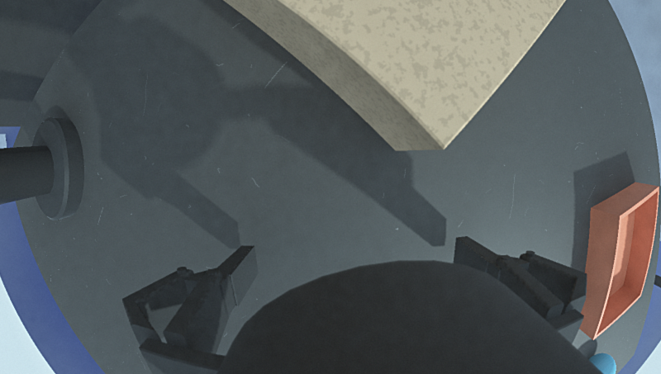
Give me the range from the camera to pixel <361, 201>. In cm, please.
13.8 cm
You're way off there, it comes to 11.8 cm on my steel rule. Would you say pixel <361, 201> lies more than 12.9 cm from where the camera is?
nope
